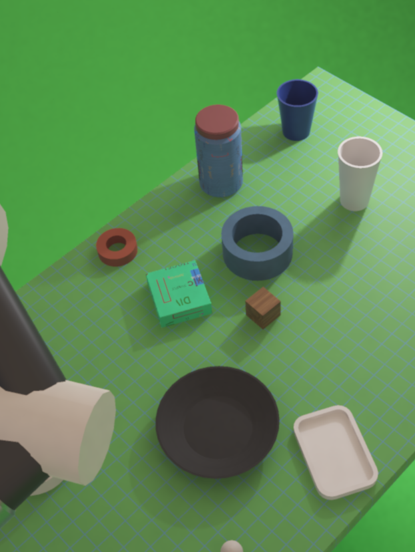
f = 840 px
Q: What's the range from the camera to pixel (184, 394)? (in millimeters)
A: 1145 millimetres
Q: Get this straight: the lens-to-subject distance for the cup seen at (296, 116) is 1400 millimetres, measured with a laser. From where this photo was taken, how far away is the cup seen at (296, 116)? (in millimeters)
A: 1400 millimetres
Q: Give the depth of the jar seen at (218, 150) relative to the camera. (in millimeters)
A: 1295 millimetres
